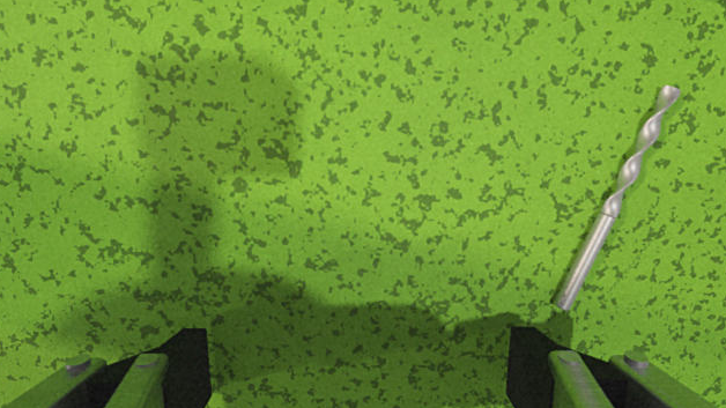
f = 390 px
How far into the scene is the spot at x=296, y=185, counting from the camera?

101mm

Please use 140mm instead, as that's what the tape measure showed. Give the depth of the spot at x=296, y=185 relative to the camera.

140mm

